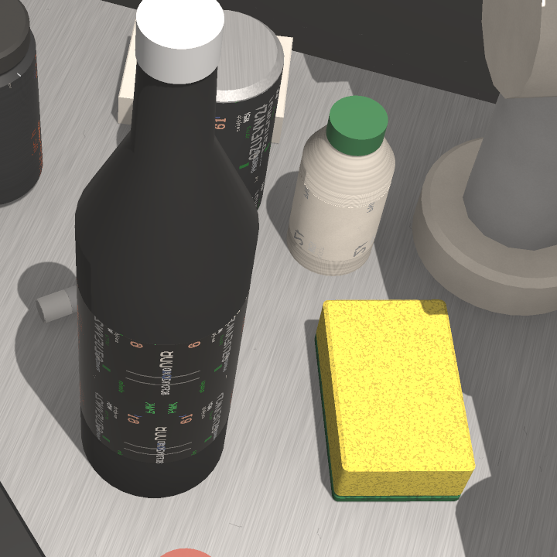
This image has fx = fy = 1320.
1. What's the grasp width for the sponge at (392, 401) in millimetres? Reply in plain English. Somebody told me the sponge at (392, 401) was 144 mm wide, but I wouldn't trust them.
Measured across, the sponge at (392, 401) comes to 70 mm.
